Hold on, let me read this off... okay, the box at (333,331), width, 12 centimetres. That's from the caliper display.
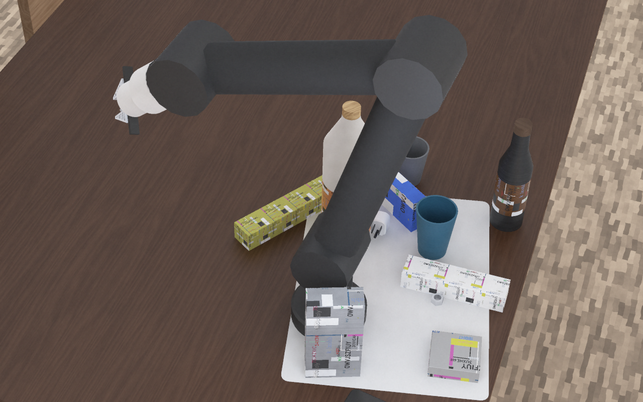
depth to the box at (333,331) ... 241 centimetres
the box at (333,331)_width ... 12 centimetres
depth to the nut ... 266 centimetres
